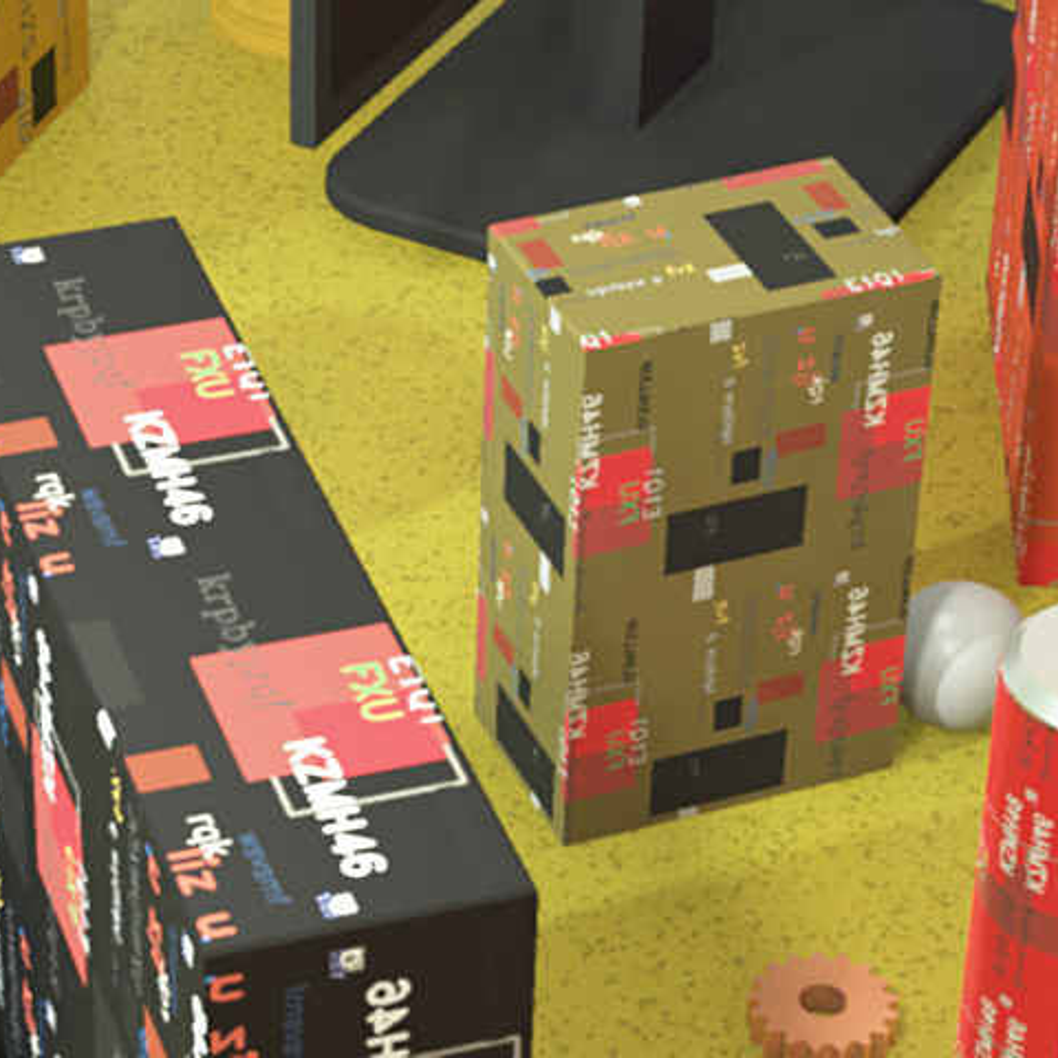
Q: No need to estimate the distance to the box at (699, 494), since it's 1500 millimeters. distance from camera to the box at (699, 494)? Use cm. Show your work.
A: Depth = 150.0 cm (your figure)
So the depth is 150.0 cm.
